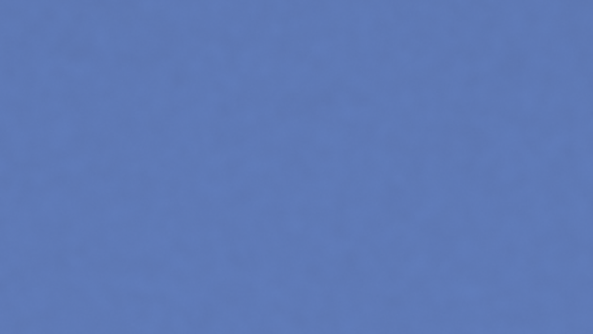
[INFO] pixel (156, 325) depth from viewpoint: 0.28 m
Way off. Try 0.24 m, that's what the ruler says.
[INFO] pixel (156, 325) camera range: 0.24 m
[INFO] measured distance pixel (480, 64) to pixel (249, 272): 0.05 m
